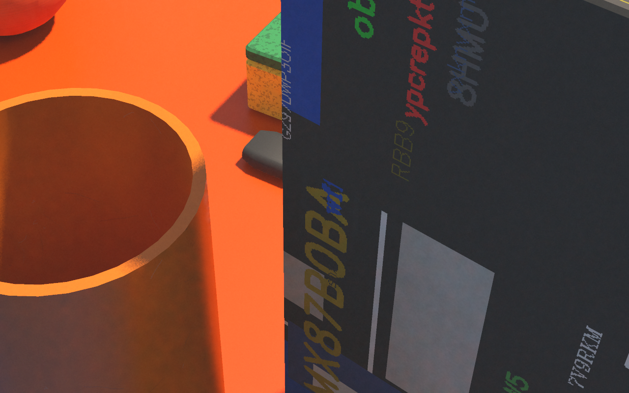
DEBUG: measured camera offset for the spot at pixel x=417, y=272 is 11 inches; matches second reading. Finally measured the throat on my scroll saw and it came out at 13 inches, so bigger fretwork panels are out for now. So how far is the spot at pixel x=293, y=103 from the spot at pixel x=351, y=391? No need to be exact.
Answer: Approx. 5 inches
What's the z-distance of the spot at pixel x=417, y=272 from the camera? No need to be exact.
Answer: 11 inches
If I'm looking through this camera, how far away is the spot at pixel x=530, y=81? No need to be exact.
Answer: Approx. 8 inches
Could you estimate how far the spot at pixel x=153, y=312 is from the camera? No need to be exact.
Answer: Approx. 11 inches
